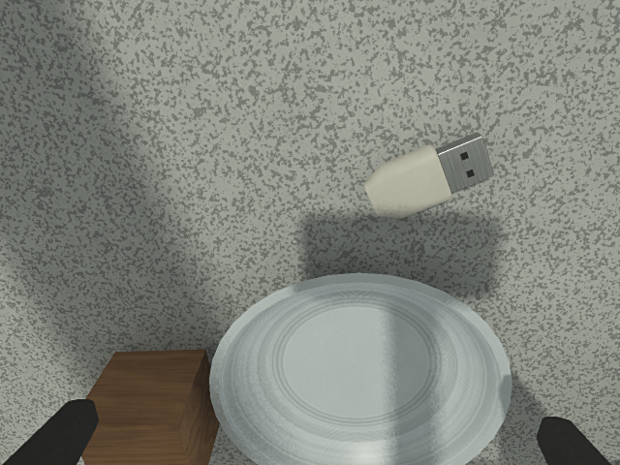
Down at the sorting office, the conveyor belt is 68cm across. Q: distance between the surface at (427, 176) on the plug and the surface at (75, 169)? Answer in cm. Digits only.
10.1

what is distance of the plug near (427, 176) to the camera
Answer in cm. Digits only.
12

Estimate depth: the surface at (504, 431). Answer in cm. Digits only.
17.2

